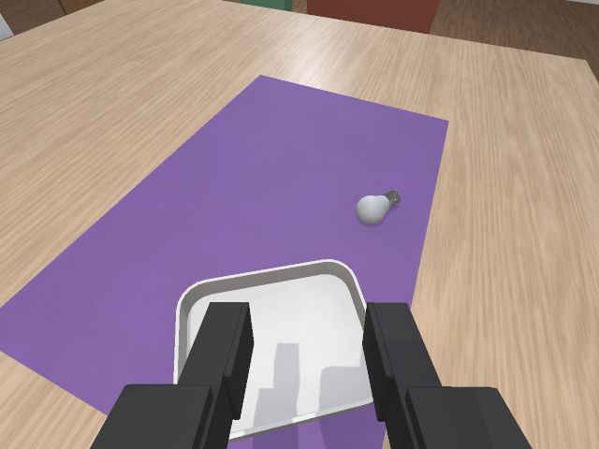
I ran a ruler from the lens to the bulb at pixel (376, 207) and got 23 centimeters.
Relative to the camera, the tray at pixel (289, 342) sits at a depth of 18 centimeters.
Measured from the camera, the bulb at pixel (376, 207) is 23 centimeters away.
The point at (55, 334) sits 19 centimeters from the camera.
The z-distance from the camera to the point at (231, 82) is 39 centimeters.
